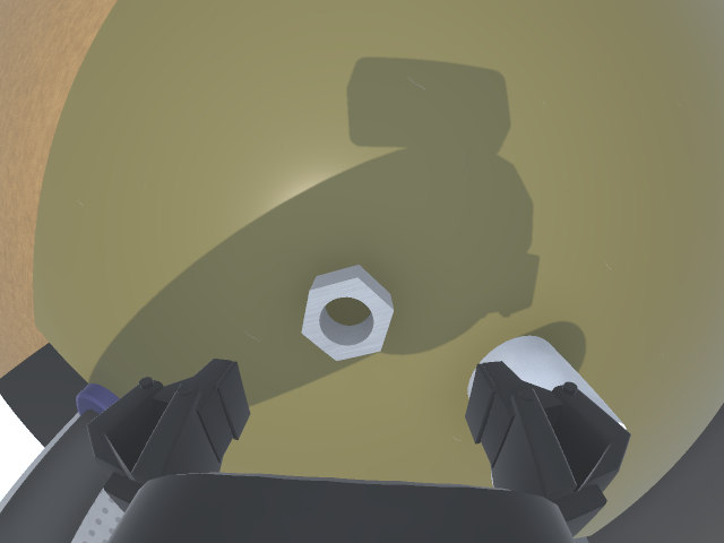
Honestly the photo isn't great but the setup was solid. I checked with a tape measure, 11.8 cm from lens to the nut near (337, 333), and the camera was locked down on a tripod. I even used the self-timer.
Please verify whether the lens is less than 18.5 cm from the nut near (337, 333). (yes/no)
Yes.
